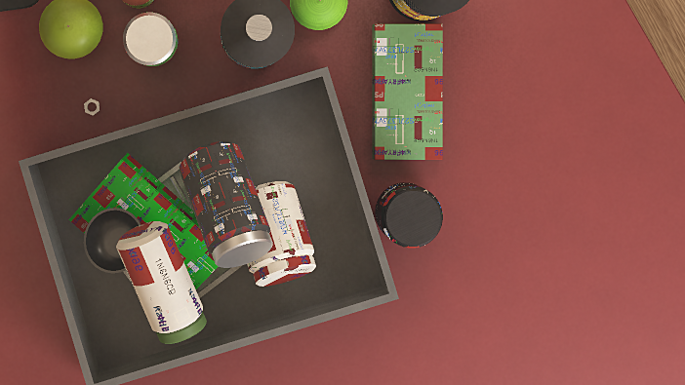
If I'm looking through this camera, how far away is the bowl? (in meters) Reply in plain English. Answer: That's 2.46 m.
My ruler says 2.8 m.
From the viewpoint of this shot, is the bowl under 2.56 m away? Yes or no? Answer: No.
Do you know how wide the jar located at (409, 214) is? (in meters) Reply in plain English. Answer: 0.1 m
